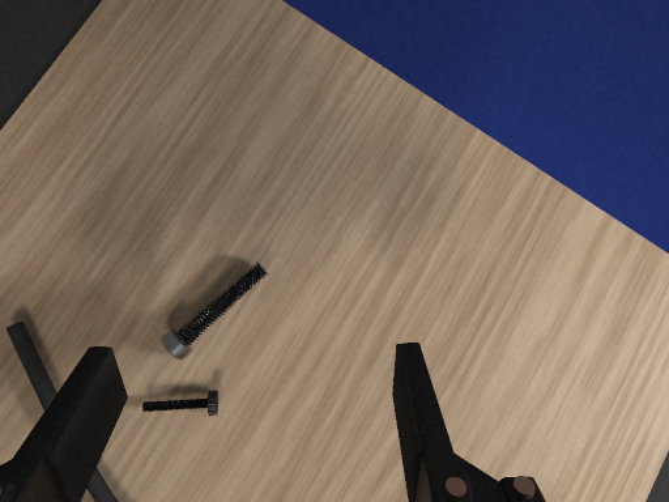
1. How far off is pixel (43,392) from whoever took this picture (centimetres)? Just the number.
18.1
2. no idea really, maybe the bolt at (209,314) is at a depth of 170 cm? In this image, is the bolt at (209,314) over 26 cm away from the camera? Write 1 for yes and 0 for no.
0
